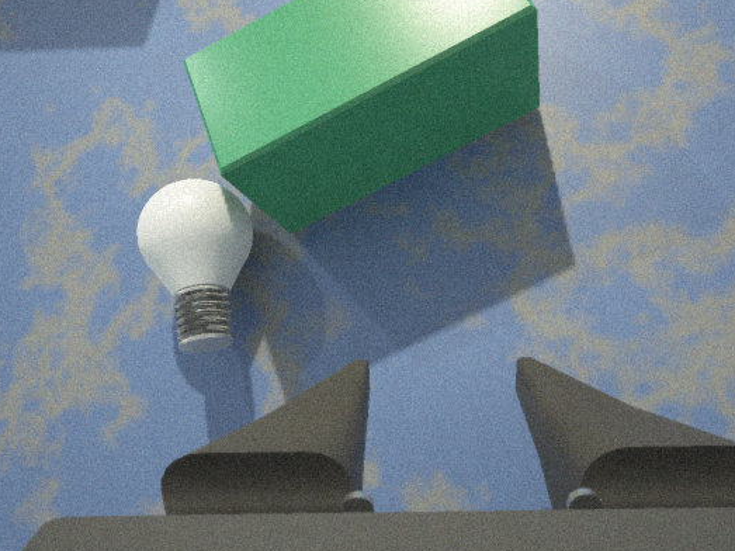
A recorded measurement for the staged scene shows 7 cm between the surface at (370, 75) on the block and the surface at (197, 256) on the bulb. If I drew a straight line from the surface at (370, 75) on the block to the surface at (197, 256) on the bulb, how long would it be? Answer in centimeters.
7 cm
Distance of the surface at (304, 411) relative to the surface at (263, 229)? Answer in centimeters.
About 10 cm
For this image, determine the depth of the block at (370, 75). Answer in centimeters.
About 14 cm
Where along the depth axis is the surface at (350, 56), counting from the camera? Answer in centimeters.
About 15 cm
